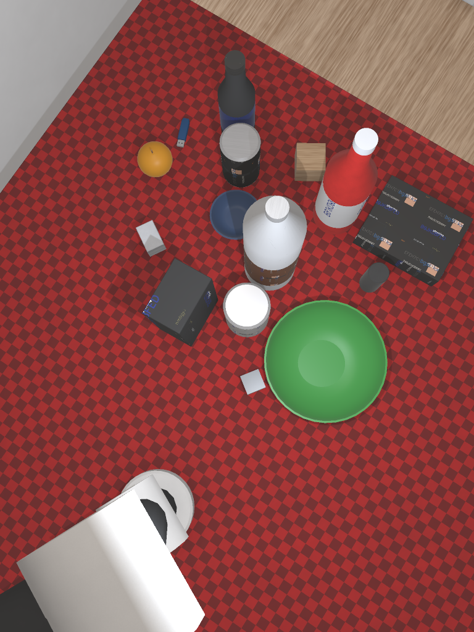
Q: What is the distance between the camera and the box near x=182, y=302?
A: About 87.6 cm
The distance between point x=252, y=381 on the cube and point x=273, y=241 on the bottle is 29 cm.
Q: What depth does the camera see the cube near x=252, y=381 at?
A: About 100.8 cm
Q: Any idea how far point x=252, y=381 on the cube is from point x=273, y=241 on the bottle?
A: 29 cm
